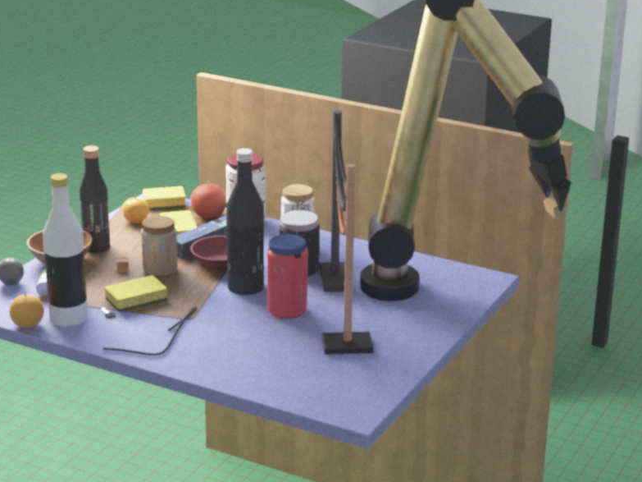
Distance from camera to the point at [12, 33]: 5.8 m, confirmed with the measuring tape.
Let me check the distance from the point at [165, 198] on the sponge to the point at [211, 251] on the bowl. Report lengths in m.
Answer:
Approximately 0.2 m.
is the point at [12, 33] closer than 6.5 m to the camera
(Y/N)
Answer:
Y.
